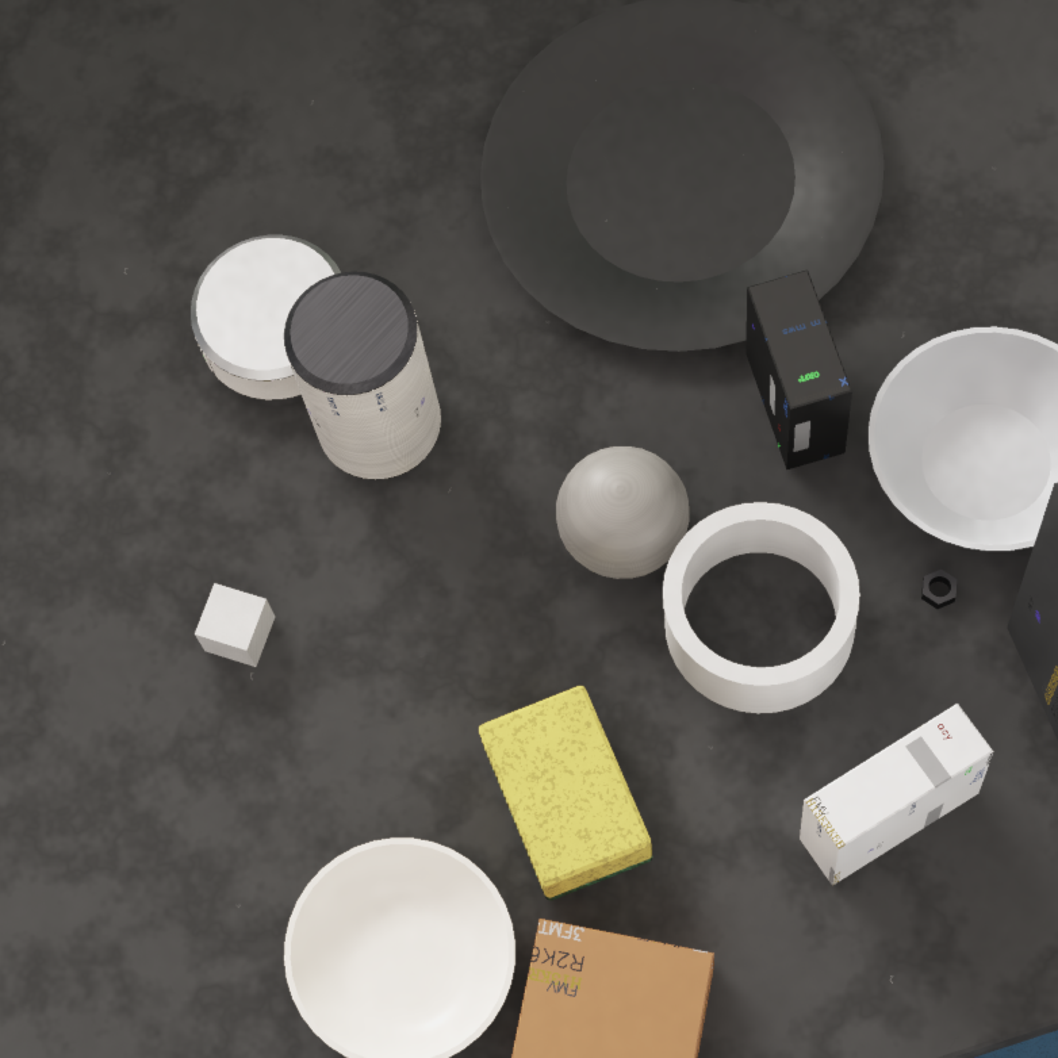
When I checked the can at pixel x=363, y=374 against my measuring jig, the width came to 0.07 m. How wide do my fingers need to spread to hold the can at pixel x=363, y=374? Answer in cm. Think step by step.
Physical size ≈ 7.0 cm (as stated)
So the width is 7.0 cm.
